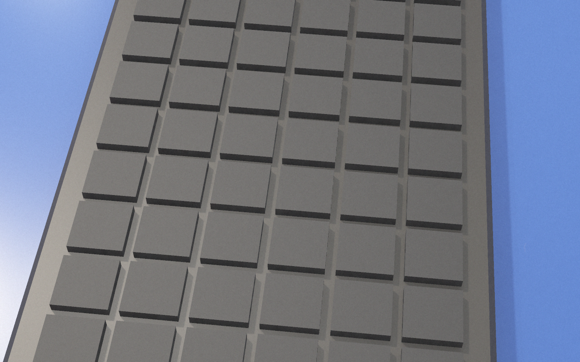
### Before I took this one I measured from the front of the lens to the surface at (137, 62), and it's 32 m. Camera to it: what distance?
32 m can't be right. It looks like about 31.9 cm.

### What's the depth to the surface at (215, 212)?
About 28.2 cm

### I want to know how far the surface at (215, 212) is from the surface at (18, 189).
About 6.9 cm

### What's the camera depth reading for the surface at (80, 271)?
About 27 cm

